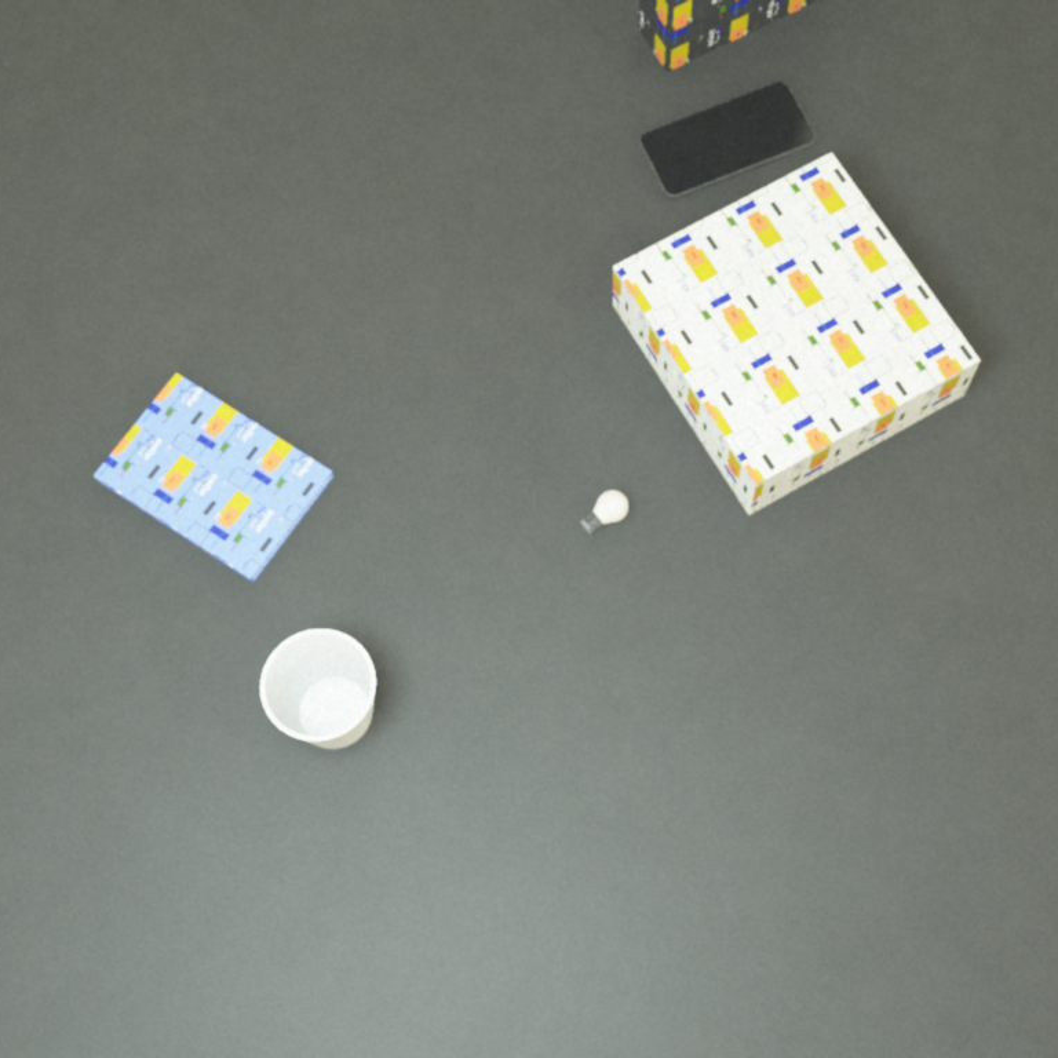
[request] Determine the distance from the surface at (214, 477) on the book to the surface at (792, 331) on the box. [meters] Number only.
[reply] 0.52
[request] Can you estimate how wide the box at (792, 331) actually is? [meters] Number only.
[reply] 0.24
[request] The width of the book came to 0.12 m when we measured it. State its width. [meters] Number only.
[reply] 0.12
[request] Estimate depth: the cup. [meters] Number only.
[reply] 1.53
